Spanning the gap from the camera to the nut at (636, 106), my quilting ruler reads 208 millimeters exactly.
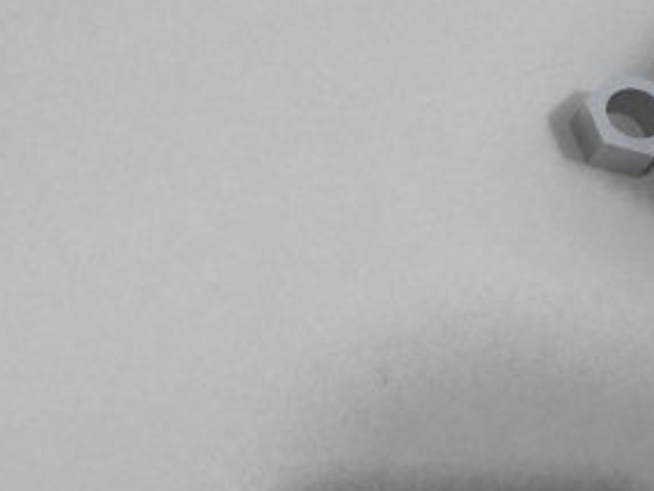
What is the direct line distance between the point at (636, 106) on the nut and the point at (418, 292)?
64 millimeters.
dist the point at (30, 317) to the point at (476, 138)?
101 millimeters.
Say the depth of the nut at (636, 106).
208 millimeters.
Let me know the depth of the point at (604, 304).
193 millimeters.
